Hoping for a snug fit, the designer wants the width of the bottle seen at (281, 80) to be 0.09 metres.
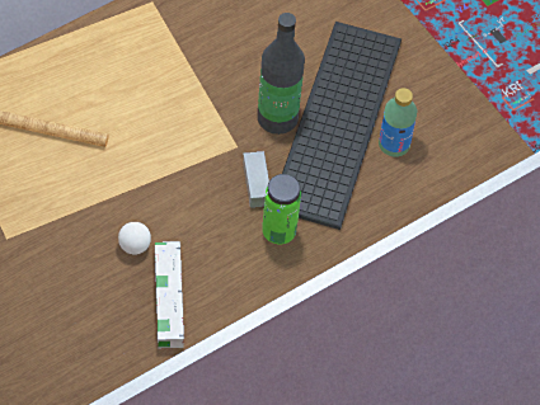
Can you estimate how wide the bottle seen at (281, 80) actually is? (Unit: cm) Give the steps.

Depth: about 320.5 cm
Endpoints: (261, 71), (303, 75)
Size in the image = sqrt((303 - 261)^2 + (75 - 71)^2) = 42 px
Focal length: about 1820 px
Physical size = depth * size in the image / focal length = 320.5 * 42 / 1820 = 7.4 cm
